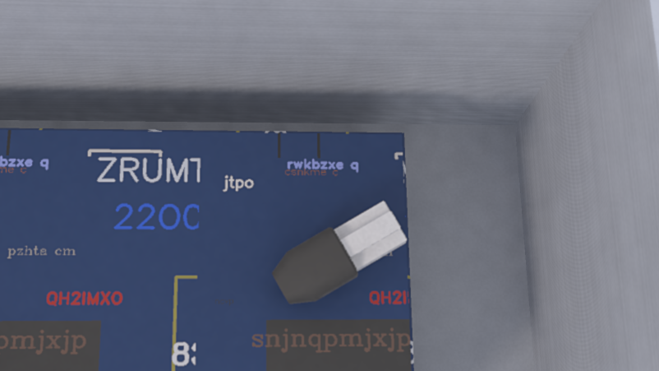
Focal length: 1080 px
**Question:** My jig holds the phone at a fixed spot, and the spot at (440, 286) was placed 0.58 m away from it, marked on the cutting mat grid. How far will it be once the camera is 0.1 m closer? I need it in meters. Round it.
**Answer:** That would be 0.48 m.

